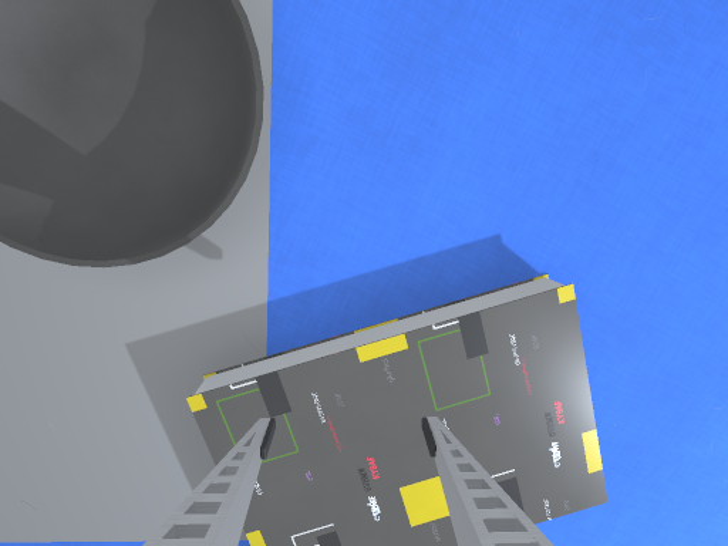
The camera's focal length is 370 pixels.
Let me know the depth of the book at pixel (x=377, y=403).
8.1 inches.

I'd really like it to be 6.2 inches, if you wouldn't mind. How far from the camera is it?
8.1 inches.

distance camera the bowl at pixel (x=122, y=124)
7.4 inches.

